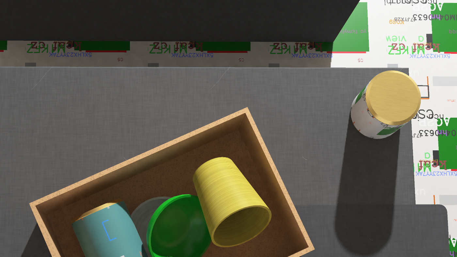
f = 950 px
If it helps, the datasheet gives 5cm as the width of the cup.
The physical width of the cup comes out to 5cm.
